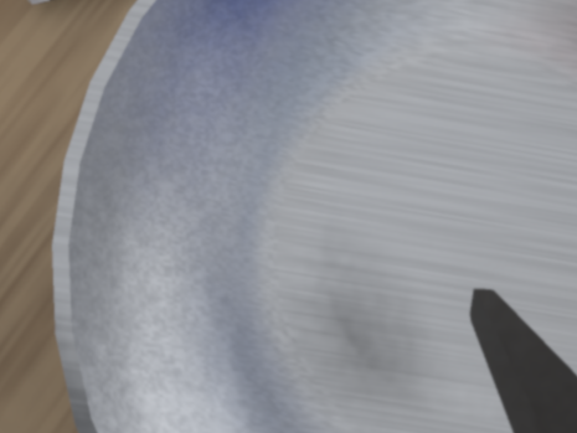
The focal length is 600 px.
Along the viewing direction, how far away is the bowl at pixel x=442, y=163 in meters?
0.155 m
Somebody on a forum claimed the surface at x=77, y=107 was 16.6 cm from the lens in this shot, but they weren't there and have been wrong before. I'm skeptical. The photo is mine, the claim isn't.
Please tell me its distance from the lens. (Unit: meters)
0.159 m
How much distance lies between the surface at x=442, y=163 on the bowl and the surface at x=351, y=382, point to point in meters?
0.06 m
